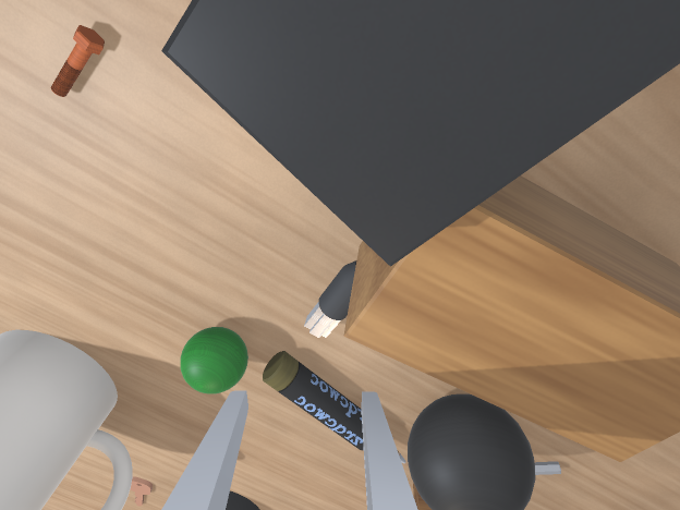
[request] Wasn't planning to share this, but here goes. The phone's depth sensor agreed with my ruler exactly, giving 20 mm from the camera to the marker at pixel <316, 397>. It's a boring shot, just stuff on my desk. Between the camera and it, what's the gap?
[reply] Roughly 19.6 centimetres. The 20 mm figure must have the wrong number or unit.
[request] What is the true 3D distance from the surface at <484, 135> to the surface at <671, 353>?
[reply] Approx. 8.9 centimetres.
